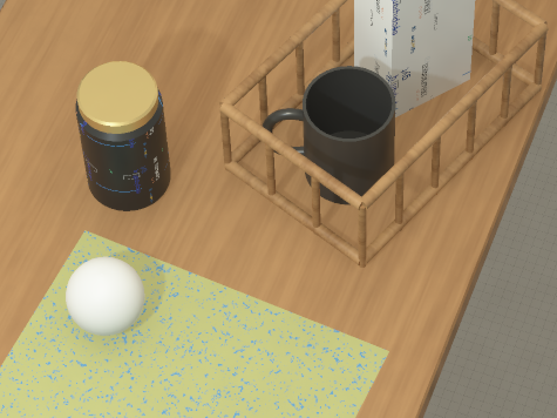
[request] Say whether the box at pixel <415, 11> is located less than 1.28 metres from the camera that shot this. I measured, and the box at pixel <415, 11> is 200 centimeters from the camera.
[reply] No.
